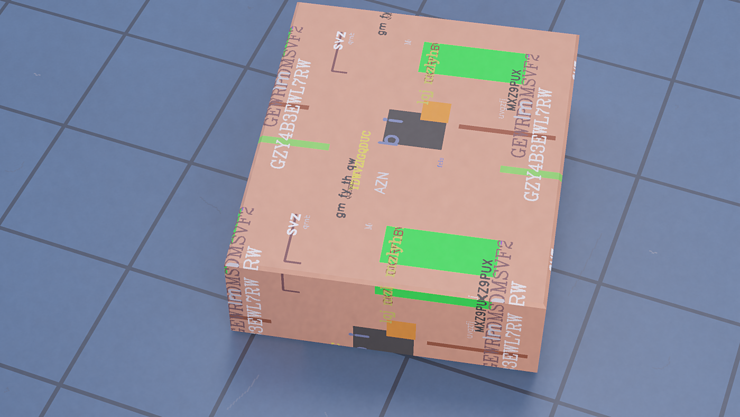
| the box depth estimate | 39.3 cm |
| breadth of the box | 7.3 cm |
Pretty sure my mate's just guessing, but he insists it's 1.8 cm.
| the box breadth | 7.3 cm |
